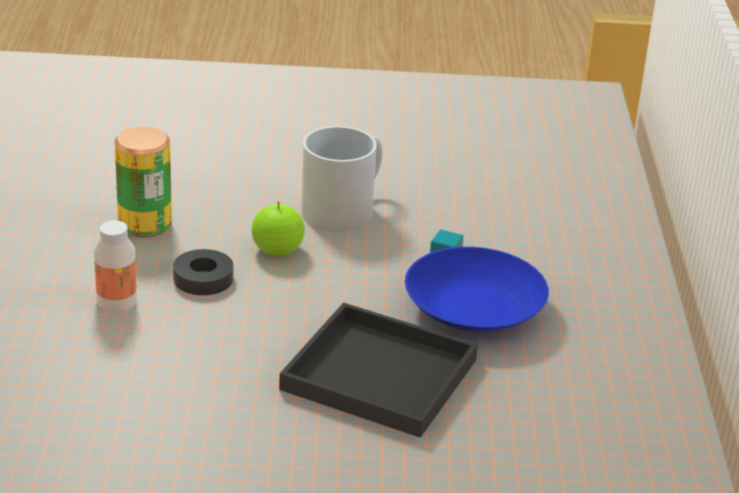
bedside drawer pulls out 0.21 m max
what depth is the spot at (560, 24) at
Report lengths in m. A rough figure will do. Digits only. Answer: 4.3
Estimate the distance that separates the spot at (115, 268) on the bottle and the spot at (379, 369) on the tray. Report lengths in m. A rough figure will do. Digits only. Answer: 0.3
